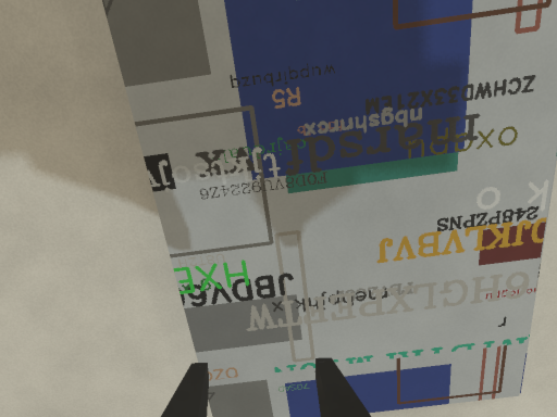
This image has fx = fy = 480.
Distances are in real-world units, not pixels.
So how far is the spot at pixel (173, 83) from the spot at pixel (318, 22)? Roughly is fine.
4 cm.
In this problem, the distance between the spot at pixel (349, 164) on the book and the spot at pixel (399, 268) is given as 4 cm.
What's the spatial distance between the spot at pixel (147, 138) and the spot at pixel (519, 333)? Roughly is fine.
14 cm.
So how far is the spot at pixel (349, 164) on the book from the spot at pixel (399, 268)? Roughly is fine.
4 cm.
